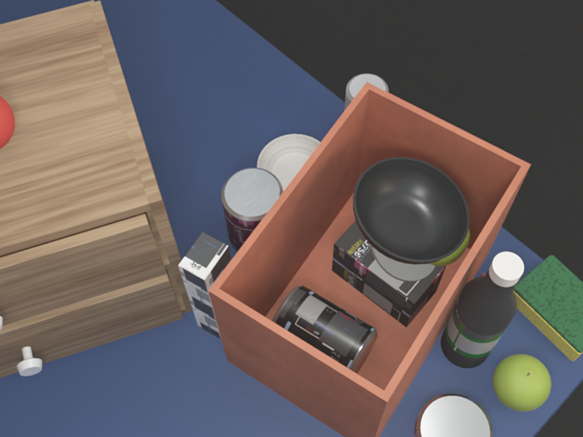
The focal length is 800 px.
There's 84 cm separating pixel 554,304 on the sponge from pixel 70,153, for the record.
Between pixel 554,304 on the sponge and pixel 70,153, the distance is 84 cm.
